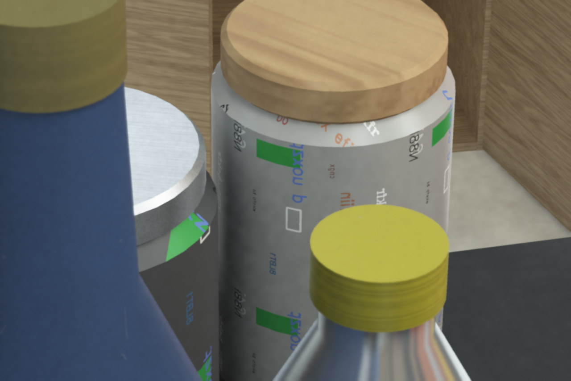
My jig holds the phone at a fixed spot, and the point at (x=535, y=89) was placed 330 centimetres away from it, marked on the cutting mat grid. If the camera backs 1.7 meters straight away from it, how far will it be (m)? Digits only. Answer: 5
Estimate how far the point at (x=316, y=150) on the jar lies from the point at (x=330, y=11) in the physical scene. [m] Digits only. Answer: 0.072
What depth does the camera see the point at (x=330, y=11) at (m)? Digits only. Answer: 0.991
